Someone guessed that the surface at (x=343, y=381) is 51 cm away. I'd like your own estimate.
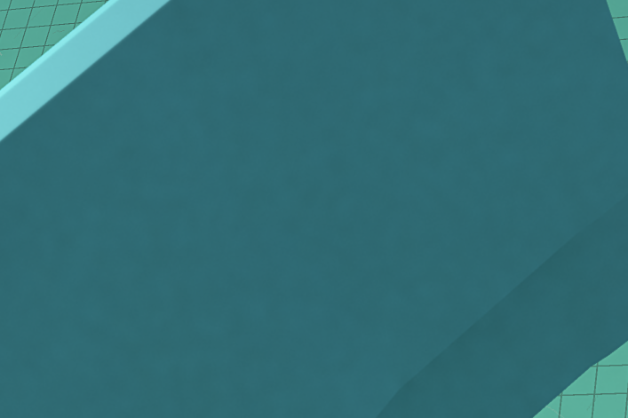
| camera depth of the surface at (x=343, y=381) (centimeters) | 57 |
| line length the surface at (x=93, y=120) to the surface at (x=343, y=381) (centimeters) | 12 |
